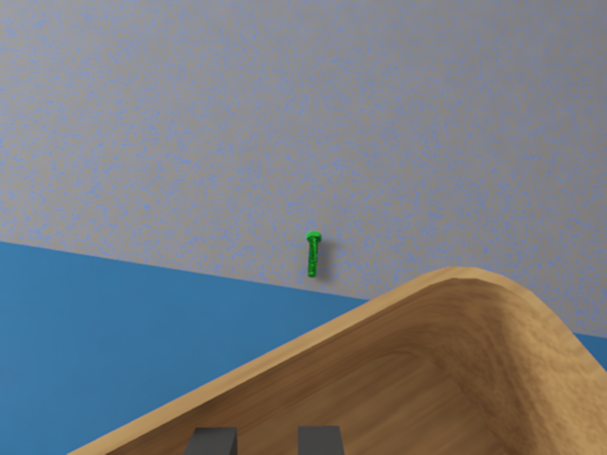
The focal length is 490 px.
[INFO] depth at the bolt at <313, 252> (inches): 10.8
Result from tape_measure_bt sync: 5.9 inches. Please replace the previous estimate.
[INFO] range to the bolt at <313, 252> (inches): 5.9
